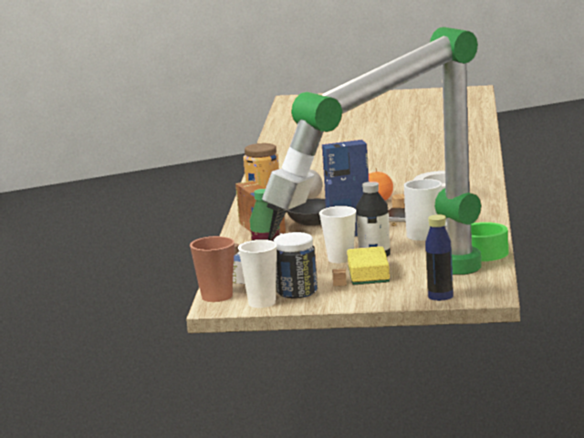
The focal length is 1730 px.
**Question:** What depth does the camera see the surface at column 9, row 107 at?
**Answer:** approx. 6.28m

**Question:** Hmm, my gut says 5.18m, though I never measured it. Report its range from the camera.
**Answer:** approx. 6.28m

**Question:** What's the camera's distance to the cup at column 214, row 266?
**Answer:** approx. 3.12m

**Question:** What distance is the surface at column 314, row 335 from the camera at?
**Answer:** approx. 4.74m

